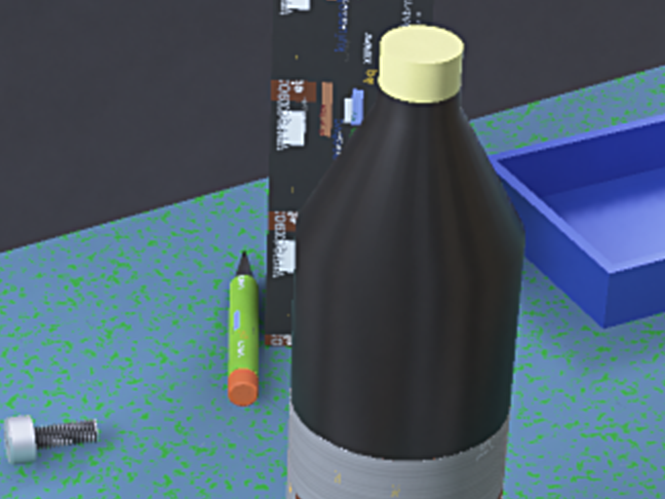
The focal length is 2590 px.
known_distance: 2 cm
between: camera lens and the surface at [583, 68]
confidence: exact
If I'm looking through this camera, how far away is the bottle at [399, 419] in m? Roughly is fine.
0.98 m

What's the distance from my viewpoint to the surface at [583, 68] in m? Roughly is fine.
2 cm can't be right. It looks like about 2.05 m.

